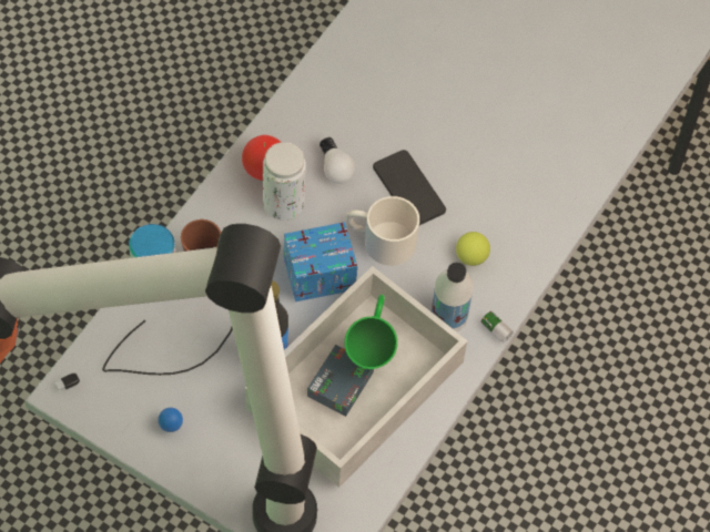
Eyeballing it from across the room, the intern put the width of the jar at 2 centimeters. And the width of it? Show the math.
Depth: about 327.8 cm
Opposite edges: (263, 181), (304, 181)
Apparent size = 304 - 263 = 41 px
Focal length: about 2010 px
Physical size = depth * apparent size / focal length = 327.8 * 41 / 2010 = 6.7 cm
